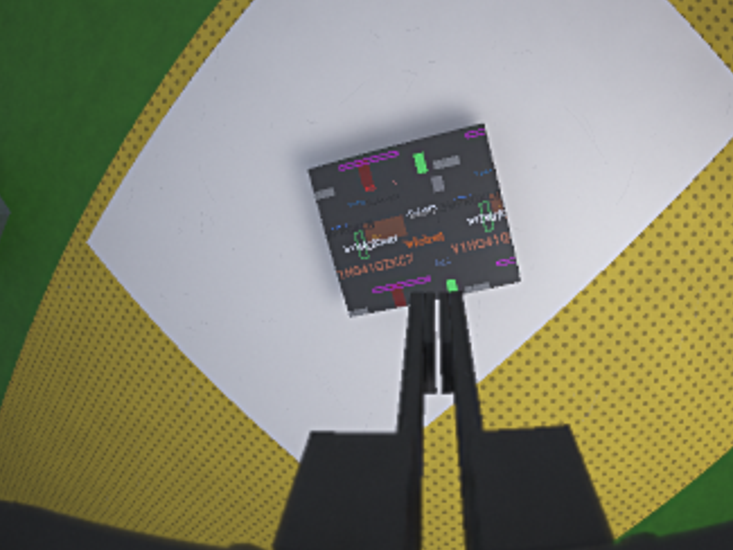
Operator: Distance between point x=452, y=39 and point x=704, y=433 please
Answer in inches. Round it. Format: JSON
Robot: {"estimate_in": 17}
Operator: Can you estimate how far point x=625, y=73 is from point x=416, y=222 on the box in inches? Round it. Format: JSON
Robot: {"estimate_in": 8}
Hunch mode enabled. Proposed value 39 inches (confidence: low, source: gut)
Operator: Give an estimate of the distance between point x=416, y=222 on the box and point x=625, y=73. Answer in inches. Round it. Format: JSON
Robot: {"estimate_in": 8}
